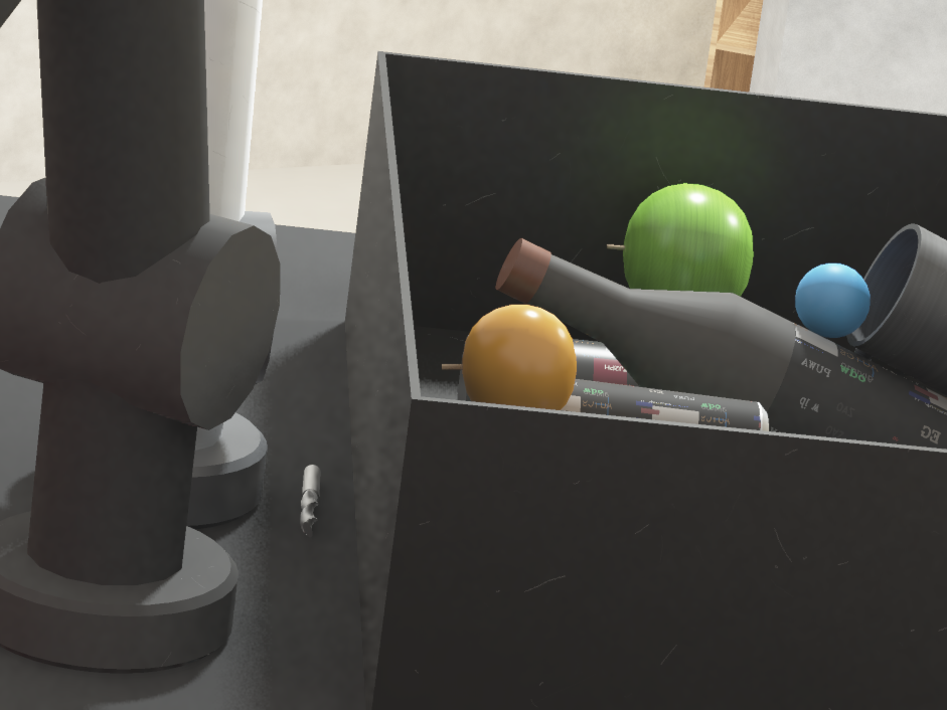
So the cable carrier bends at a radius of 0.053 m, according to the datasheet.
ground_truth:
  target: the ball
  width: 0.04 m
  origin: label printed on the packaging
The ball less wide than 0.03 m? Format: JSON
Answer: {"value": false}
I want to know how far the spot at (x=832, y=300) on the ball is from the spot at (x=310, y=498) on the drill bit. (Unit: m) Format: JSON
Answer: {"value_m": 0.3}
